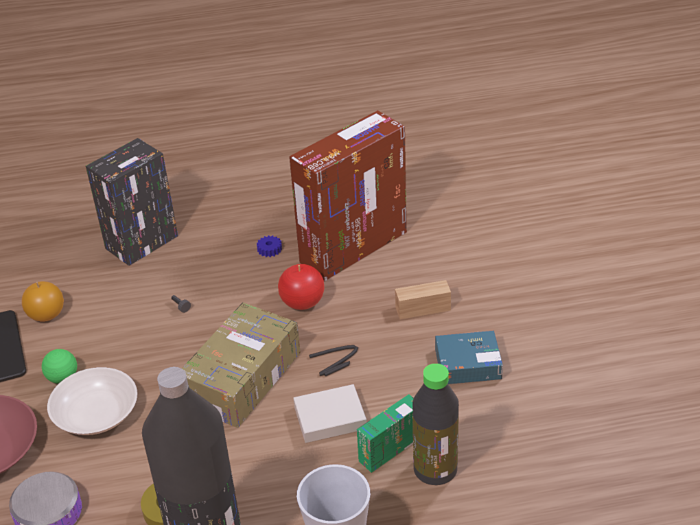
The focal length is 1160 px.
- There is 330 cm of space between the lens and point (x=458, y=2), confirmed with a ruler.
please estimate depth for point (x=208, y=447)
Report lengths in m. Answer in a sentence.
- The camera is separated from point (x=208, y=447) by 1.68 m.
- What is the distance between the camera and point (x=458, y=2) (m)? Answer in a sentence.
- Relative to the camera, point (x=458, y=2) sits at a depth of 3.3 m.
